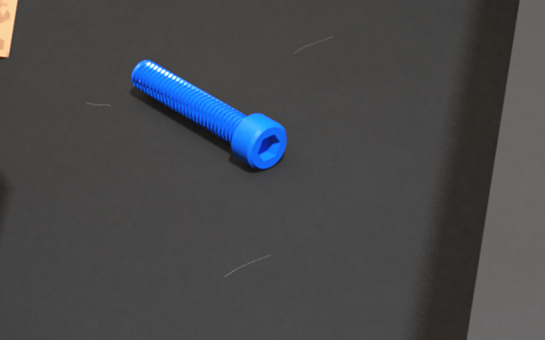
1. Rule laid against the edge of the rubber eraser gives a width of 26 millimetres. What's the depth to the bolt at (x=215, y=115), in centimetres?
59.4
